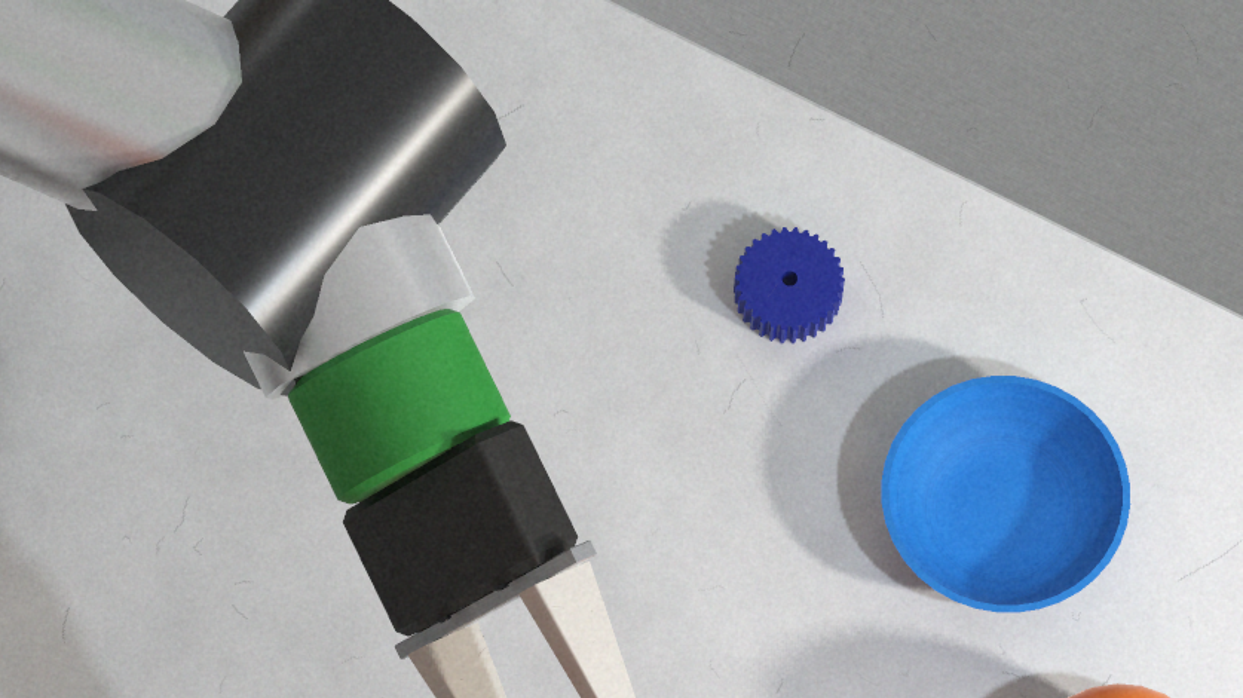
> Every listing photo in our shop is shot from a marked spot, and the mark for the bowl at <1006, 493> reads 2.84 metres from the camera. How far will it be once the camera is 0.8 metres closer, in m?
2.04
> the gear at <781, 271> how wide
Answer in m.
0.05
